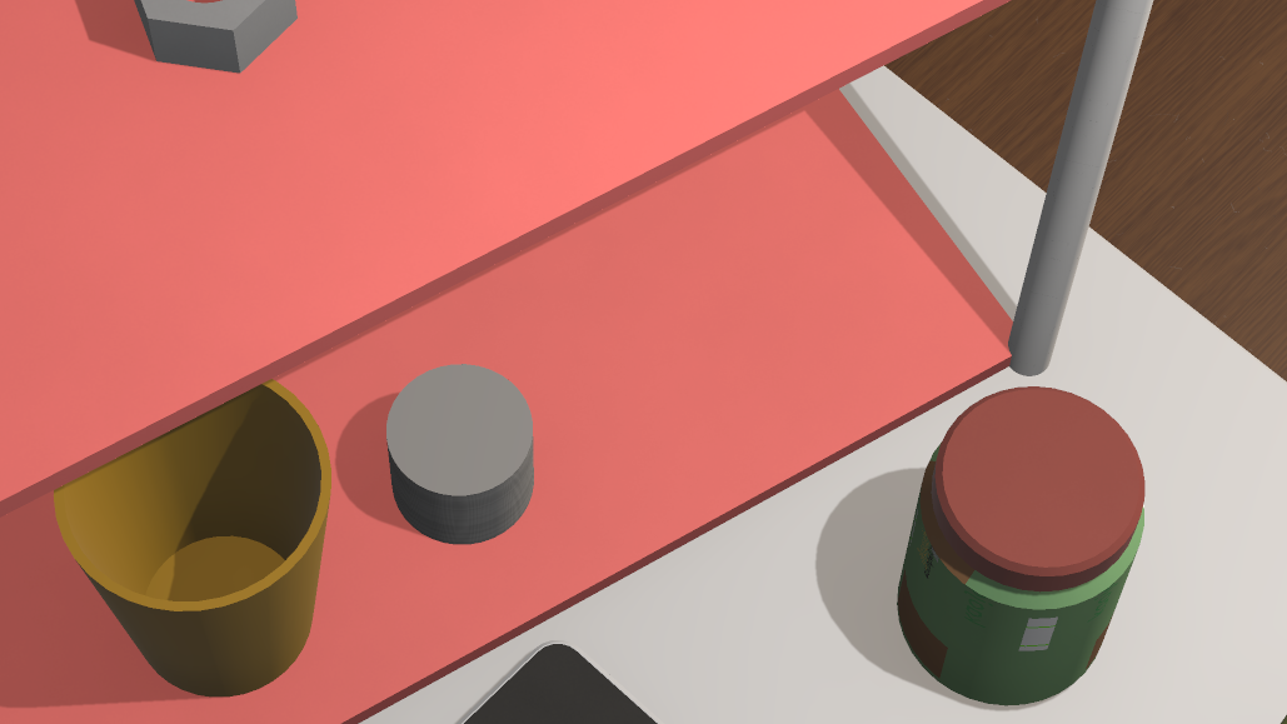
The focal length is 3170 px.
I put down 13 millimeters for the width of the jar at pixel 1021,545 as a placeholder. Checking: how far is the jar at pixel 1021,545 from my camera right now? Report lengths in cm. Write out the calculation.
Real size: about 6.5 cm
Edge pixels: (915, 515), (1126, 576)
Size in pixels = sqrt((1126 - 915)^2 + (576 - 515)^2) = 220 px
Distance = focal length * real size / size in pixels = 3170 * 6.5 / 220 = 93.7 cm
